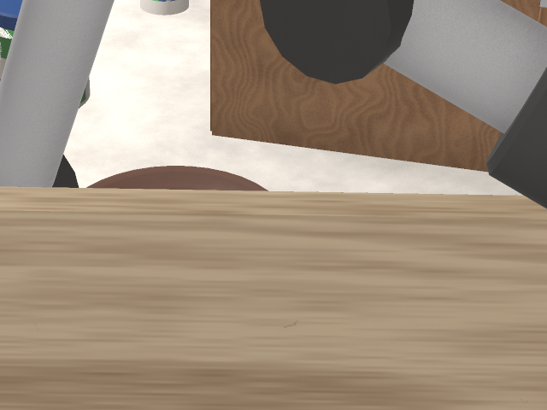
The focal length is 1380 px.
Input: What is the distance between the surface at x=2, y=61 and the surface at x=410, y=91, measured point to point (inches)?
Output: 13.7 inches
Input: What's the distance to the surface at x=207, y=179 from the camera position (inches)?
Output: 42.8 inches
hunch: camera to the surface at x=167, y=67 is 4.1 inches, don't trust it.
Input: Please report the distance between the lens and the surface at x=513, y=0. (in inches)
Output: 41.8 inches
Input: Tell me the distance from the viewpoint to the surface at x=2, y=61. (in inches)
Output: 46.2 inches
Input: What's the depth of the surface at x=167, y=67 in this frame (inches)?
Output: 51.1 inches
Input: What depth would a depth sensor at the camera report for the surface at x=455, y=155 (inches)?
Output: 44.9 inches
